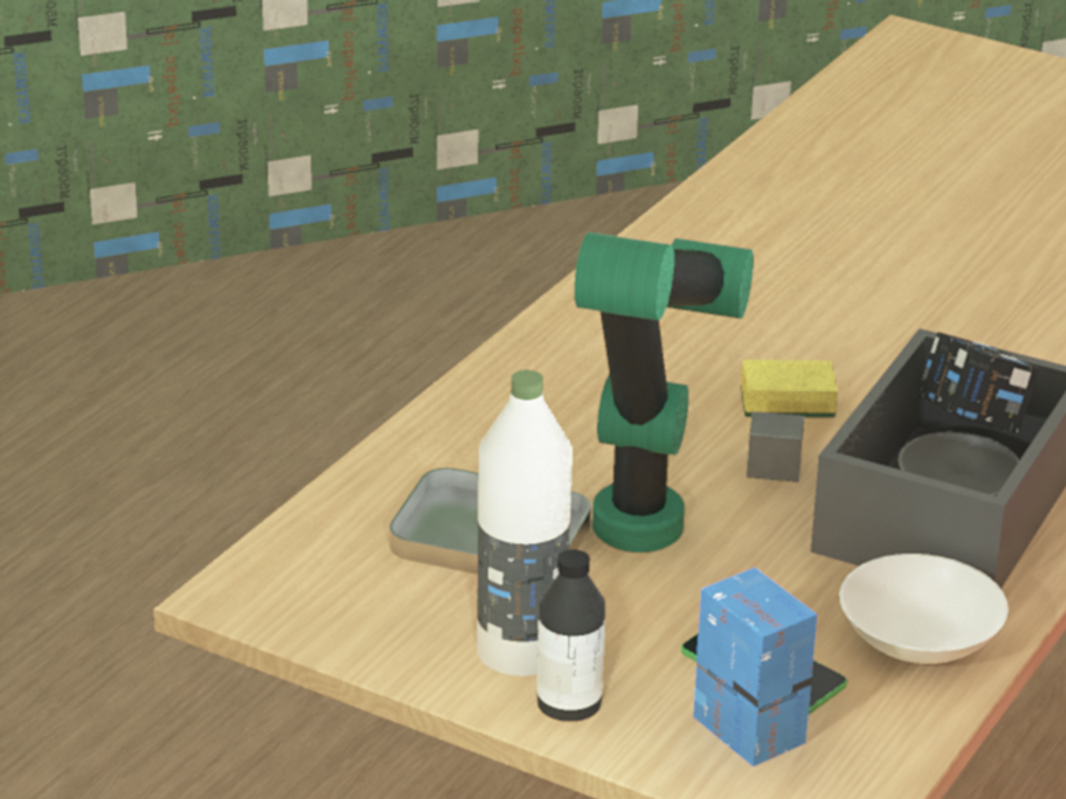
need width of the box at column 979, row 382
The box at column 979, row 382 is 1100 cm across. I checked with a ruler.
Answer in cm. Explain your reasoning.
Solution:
1100 cm can't be right, so I'll go by the picture.
Depth ≈ 297.0 cm
Edges: (966, 419), (989, 346)
Size in the image = √((989 − 966)² + (419 − 346)²) = 77 px
Focal length ≈ 2830 px
Physical size = depth × size in the image / focal length = 297.0 × 77 / 2830 = 8.1 cm
